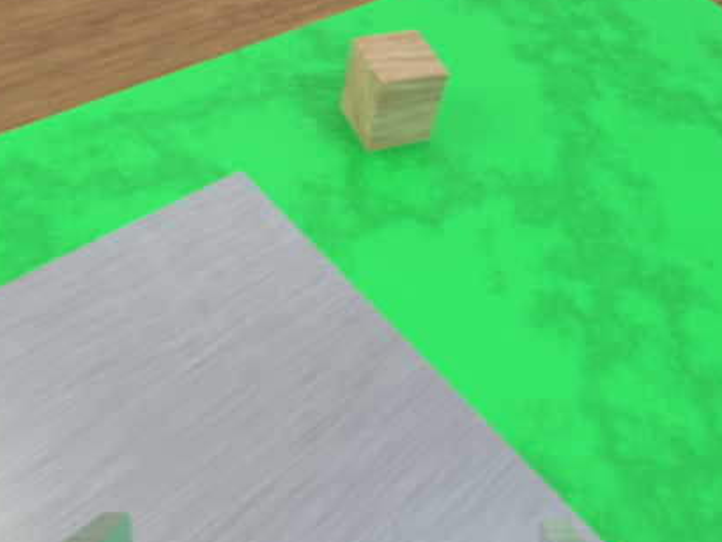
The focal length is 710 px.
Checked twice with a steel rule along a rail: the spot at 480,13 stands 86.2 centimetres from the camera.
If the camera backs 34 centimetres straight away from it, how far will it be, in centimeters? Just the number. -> 120.2
